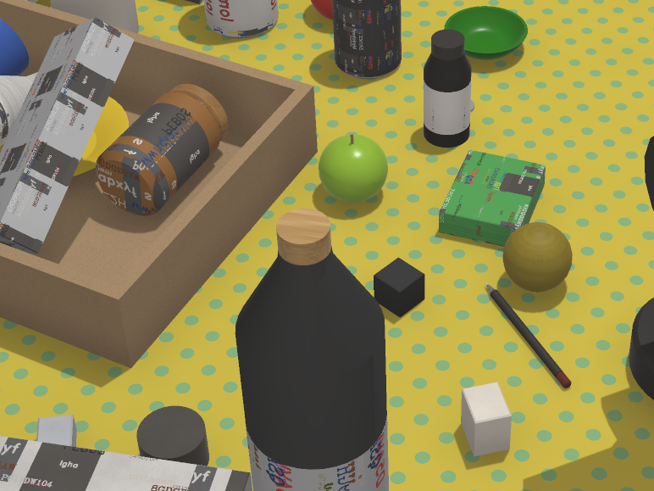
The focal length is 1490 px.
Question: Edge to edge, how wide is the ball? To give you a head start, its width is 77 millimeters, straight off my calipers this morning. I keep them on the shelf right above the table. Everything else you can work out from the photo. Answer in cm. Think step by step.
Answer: Real size ≈ 7.7 cm, as given
So the width is 7.7 cm.
